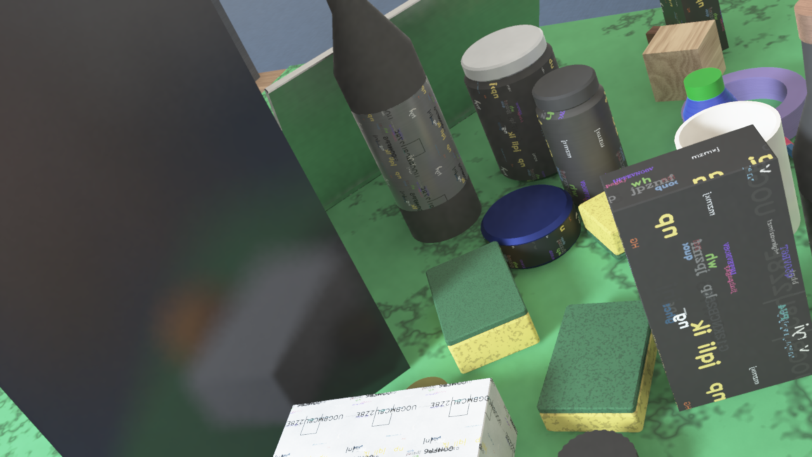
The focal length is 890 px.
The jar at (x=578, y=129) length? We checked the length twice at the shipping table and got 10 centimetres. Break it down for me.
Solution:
Actual size = 10.0 cm, as given
No estimate is needed, so the answer is 10.0 cm.
